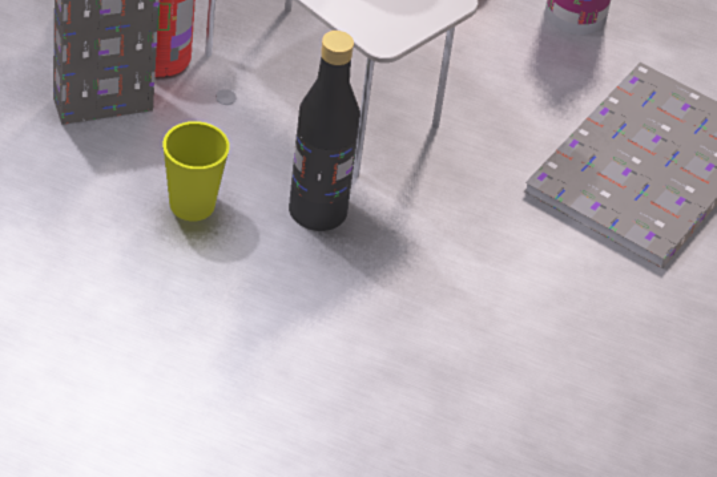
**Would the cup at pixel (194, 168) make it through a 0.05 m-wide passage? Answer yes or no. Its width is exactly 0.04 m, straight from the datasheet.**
yes

